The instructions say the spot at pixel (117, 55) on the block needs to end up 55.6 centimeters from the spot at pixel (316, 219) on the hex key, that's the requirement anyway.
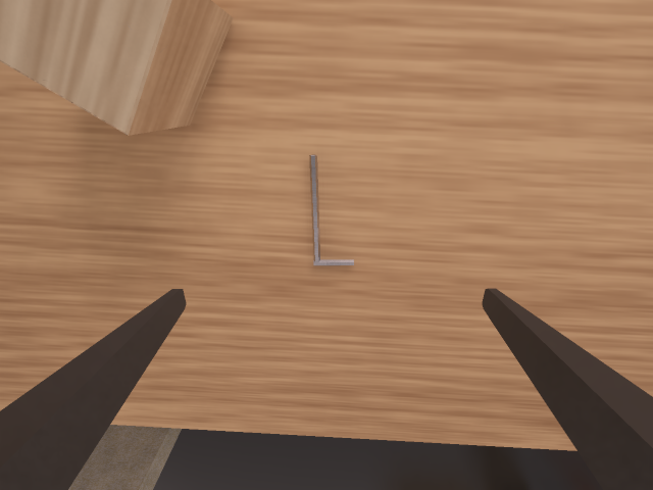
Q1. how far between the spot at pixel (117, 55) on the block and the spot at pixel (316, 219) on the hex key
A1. 10.2 centimeters

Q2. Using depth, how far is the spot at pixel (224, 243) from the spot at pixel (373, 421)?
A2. 17.8 centimeters

